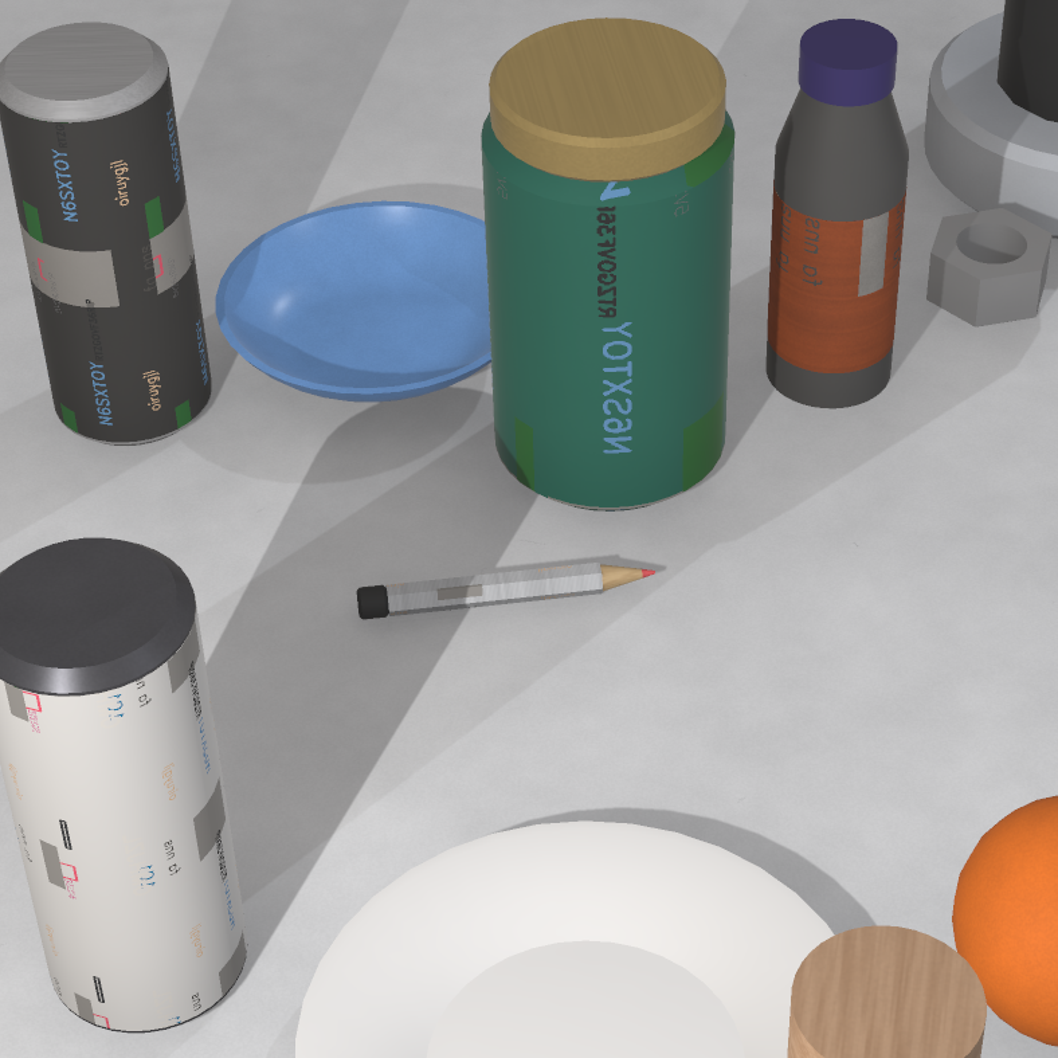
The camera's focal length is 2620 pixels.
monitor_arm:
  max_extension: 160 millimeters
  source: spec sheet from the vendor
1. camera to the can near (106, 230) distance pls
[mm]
Roughly 808 millimeters.
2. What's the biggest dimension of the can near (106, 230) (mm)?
Roughly 139 millimeters.
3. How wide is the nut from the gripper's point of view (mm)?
Roughly 40 millimeters.
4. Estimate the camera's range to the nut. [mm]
Roughly 899 millimeters.
